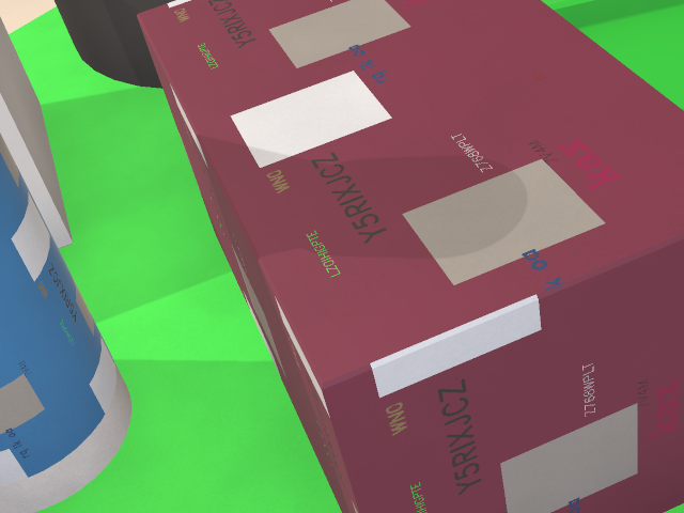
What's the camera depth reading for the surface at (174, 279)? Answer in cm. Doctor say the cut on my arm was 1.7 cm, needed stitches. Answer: 36.9
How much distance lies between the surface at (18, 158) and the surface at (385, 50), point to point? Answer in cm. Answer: 16
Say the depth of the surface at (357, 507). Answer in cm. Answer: 21.5
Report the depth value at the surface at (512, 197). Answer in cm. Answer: 21.9
